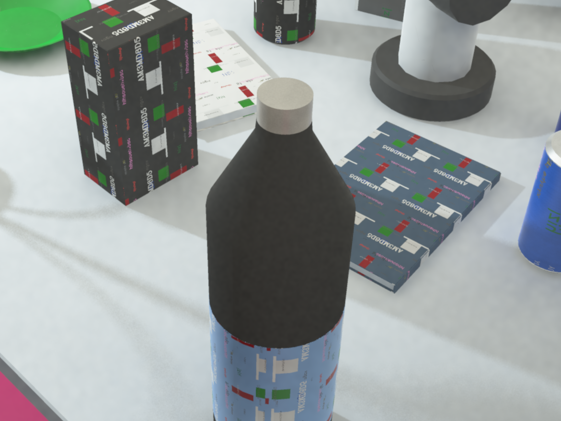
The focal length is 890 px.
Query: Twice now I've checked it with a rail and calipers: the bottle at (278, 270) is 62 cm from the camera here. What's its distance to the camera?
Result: 62 cm
